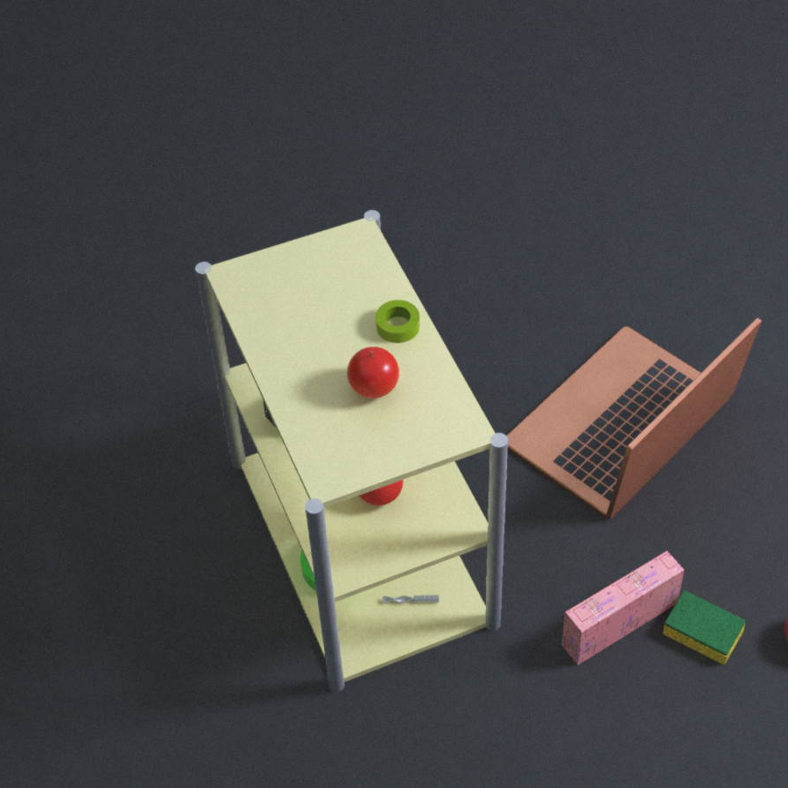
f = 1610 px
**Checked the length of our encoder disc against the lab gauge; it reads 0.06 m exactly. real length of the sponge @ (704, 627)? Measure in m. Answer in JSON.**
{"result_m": 0.1}

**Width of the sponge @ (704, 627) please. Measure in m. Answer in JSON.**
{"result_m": 0.07}

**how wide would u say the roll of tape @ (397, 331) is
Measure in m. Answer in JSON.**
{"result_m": 0.05}

